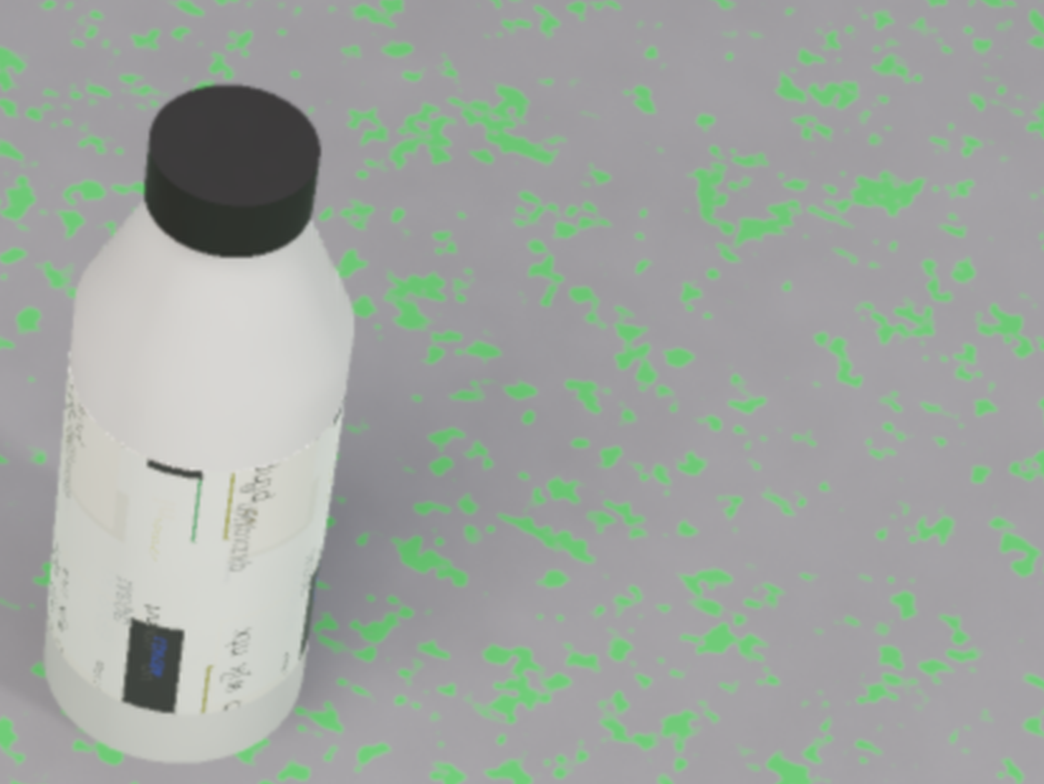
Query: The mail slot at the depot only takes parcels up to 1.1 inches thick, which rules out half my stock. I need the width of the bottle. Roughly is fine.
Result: approximately 2 inches
